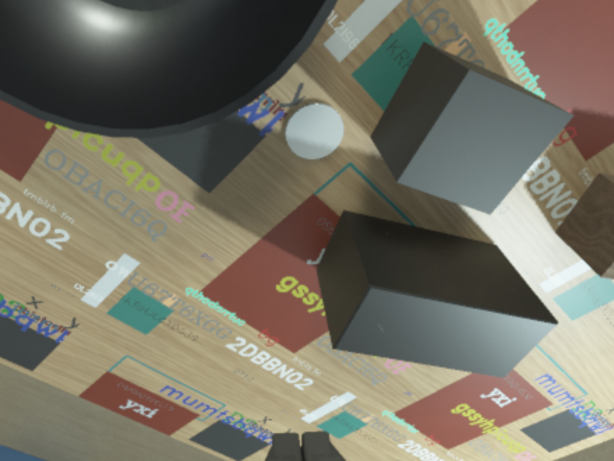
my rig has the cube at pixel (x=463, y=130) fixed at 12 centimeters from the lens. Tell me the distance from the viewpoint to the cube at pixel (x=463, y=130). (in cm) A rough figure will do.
According to the information above, 12 centimeters.
